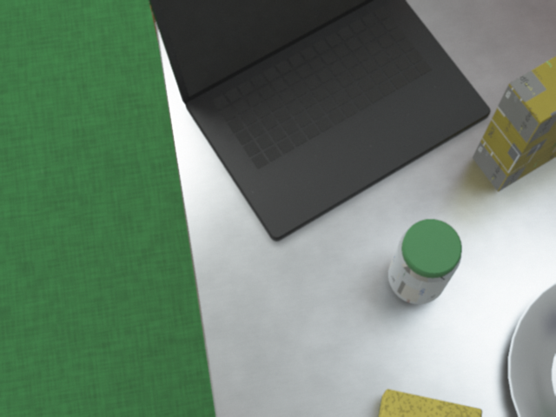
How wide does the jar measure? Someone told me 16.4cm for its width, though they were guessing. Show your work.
Distance ≈ 102.0 cm
Endpoints: (397, 244), (451, 278)
Size in pixels = sqrt((451 - 397)^2 + (278 - 244)^2) = 64 px
Focal length ≈ 930 px
True size = distance * size in pixels / focal length = 102.0 * 64 / 930 = 7.0 cm
